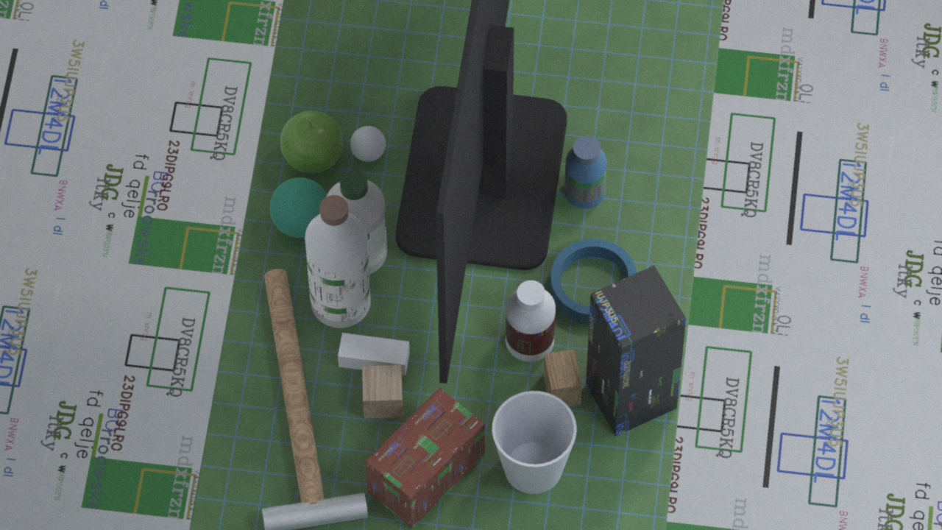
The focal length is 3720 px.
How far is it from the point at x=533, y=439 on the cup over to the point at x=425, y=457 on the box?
0.14 meters
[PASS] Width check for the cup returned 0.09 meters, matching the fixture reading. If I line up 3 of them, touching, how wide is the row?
0.27 meters
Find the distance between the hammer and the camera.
3.96 meters
